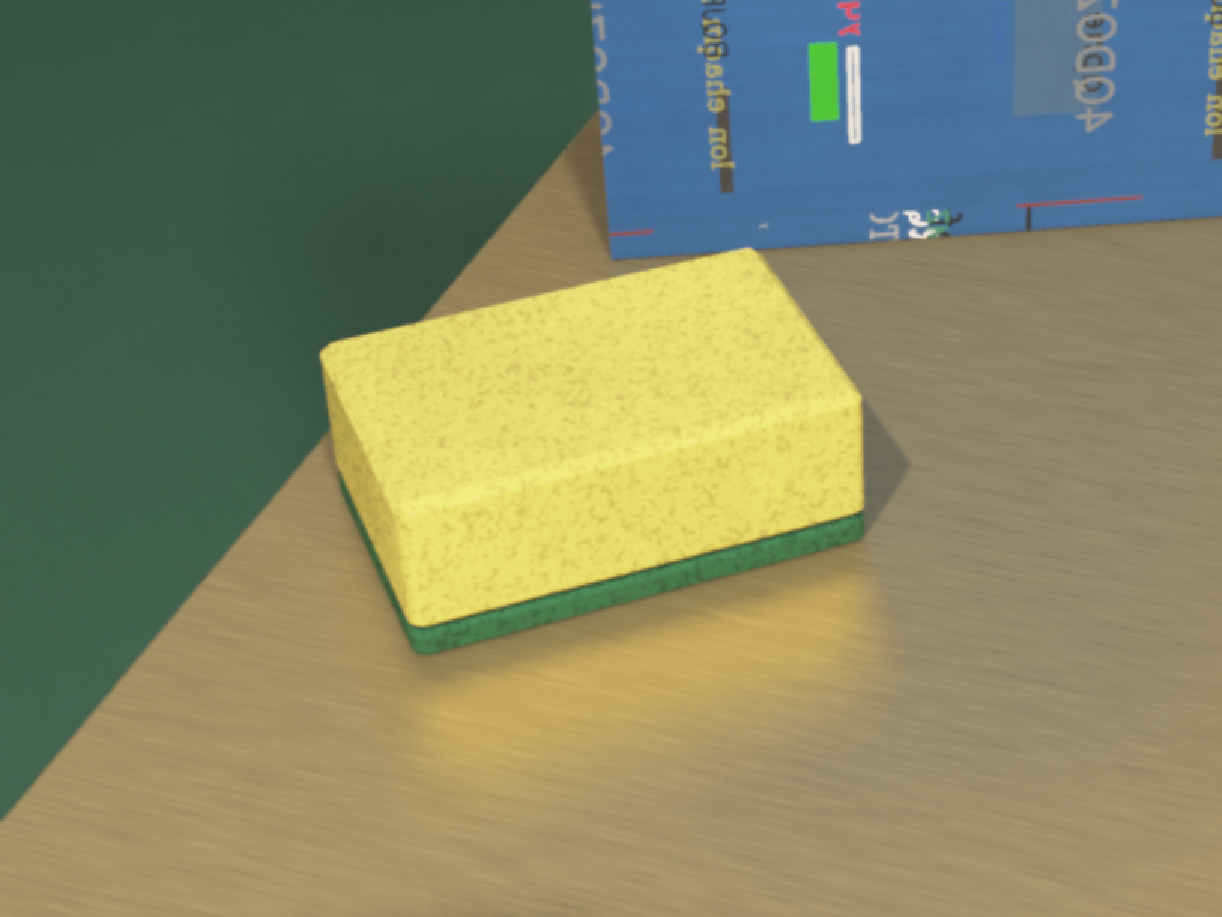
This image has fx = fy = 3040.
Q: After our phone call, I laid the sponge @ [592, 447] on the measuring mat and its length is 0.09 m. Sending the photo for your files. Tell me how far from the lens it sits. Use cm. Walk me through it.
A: Physical span = 9.0 cm (as stated)
Endpoints: (349, 507), (845, 375)
Apparent span = √((845 - 349)² + (507 - 375)²) = 513 px
Depth = focal length × physical span / apparent span = 3040 × 9.0 / 513 = 53.3 cm
